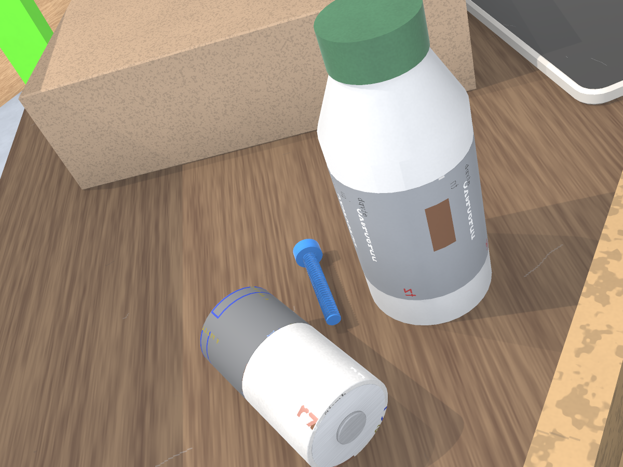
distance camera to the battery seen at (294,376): 19.4 cm
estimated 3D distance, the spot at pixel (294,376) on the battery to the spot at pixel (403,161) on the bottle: 7.2 cm
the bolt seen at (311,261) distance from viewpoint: 26 cm
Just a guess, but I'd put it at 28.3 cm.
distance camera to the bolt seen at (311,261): 26 cm
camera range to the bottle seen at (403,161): 18 cm
